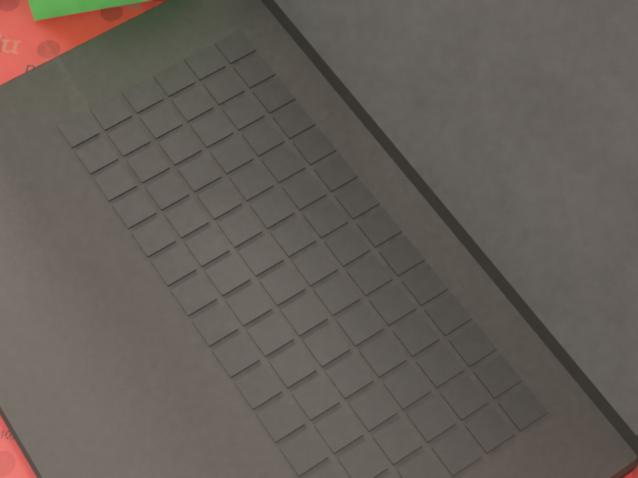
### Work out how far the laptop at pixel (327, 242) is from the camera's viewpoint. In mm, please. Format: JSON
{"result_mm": 633}

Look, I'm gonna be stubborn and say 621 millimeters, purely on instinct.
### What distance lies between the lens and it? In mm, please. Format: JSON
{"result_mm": 633}

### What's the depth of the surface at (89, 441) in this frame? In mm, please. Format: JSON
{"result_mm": 584}

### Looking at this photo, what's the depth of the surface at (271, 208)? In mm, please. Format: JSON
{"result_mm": 642}

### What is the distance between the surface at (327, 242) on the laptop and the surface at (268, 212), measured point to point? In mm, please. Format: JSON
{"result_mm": 34}

